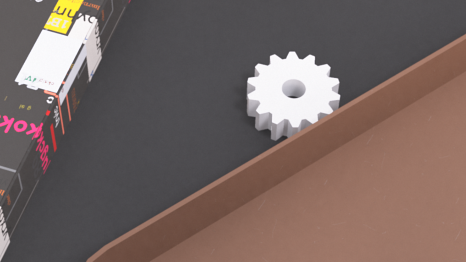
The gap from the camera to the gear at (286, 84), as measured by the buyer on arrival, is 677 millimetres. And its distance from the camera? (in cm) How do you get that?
Depth ≈ 67.7 cm, as given
So the depth is 67.7 cm.
